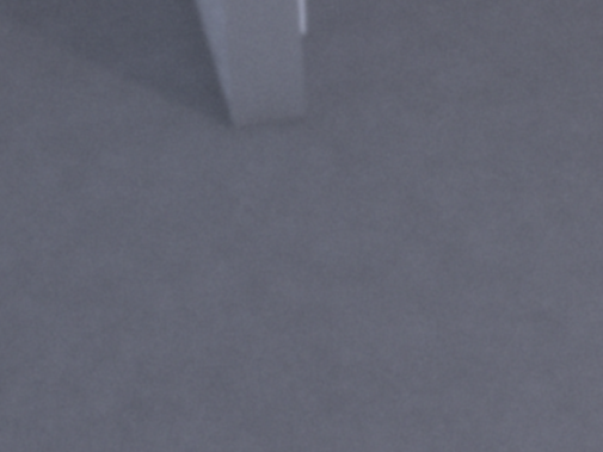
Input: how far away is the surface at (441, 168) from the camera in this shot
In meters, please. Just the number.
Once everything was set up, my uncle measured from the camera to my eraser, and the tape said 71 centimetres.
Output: 2.08
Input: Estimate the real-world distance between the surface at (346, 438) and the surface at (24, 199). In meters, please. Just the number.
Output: 0.58
